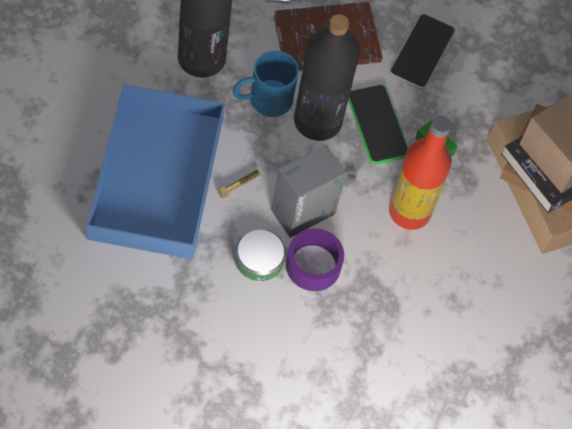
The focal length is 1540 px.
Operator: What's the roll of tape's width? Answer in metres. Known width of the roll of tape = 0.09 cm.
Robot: 0.09 cm can't be right. It looks like about 0.09 m.
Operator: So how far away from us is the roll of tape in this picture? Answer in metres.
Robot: Approx. 2.61 m
